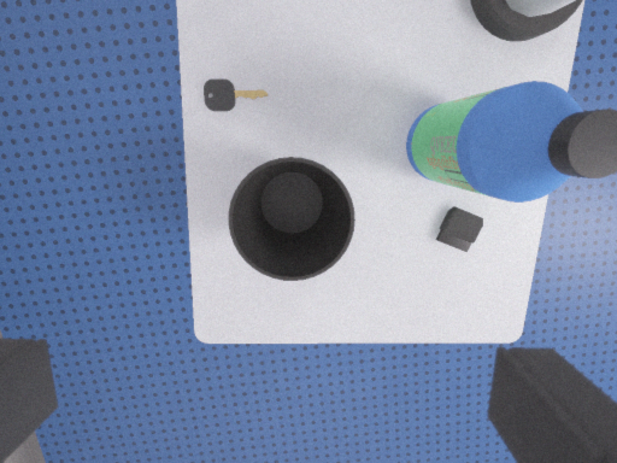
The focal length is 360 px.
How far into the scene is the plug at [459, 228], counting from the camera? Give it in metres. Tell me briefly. The depth is 0.332 metres.
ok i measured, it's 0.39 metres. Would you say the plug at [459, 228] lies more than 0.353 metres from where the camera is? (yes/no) Yes.
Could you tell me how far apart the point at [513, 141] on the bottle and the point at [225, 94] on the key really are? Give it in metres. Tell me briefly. 0.259 metres
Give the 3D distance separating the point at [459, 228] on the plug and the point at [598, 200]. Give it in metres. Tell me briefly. Straight line: 0.164 metres.
